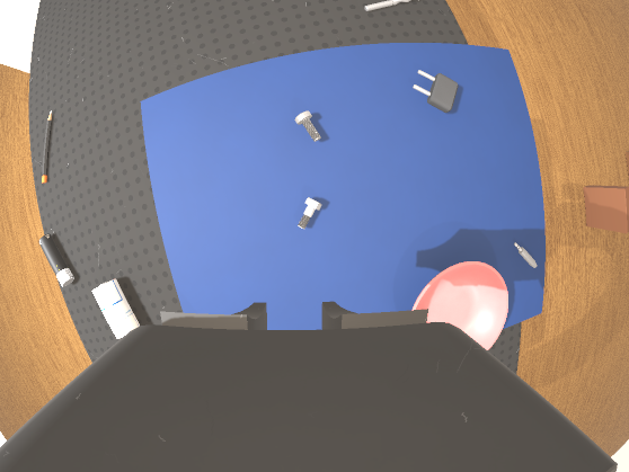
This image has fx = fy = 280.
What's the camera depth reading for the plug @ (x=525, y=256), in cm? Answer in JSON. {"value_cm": 26.2}
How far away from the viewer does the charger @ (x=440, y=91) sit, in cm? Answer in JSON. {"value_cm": 23.1}
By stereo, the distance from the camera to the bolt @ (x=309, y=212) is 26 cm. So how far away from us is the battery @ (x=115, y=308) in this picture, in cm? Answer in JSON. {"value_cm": 25.1}
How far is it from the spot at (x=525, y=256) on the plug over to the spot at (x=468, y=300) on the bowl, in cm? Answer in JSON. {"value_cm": 9.4}
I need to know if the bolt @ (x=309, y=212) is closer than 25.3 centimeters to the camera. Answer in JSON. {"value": false}
